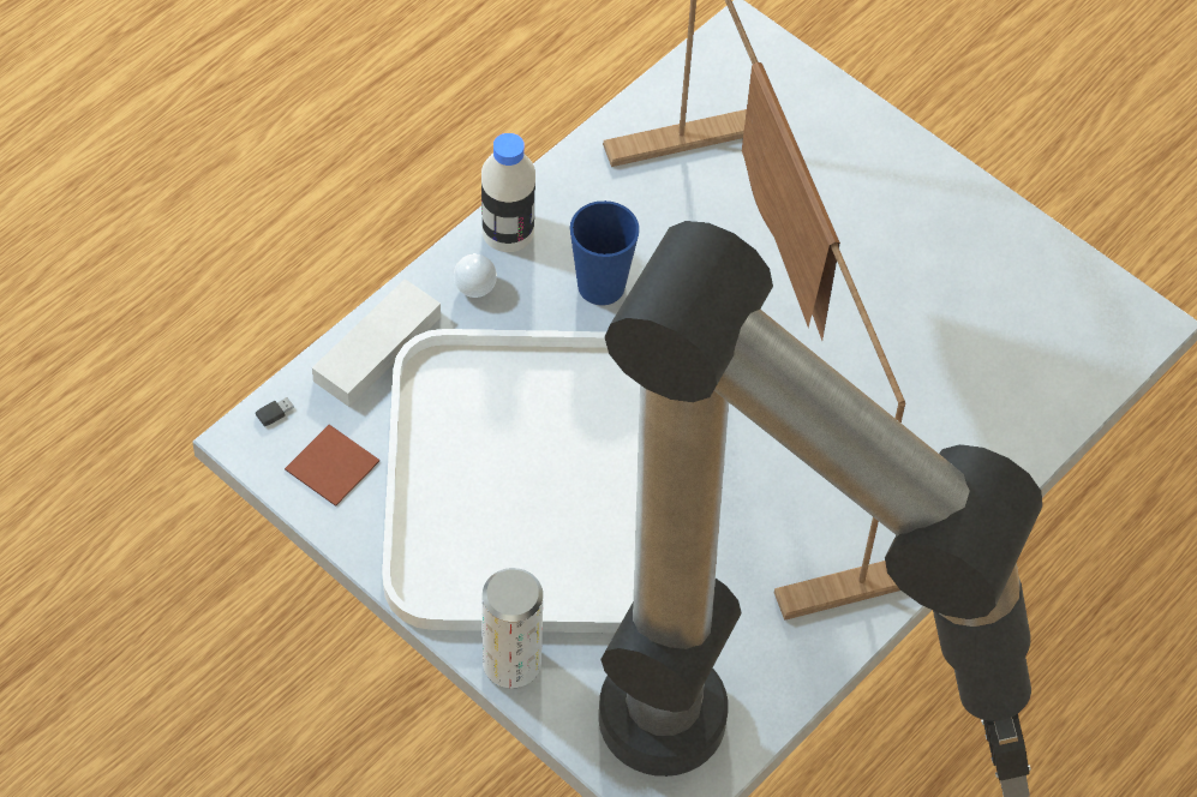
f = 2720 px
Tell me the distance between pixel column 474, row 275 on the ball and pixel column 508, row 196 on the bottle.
About 0.08 m
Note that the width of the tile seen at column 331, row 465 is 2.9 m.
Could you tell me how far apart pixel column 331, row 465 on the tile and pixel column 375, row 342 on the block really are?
About 0.13 m
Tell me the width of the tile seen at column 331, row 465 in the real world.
It looks closer to 0.06 m, so I'd double-check that 2.9 m.
